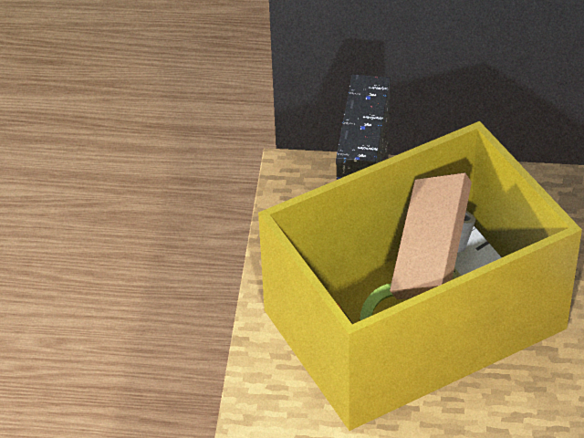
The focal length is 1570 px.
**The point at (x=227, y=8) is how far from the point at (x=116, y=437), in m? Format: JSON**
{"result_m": 1.47}

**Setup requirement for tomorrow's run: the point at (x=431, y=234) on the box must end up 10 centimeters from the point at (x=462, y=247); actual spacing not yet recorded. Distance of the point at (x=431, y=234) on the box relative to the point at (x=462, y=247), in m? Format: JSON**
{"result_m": 0.11}

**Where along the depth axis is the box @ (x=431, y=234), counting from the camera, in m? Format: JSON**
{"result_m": 2.27}

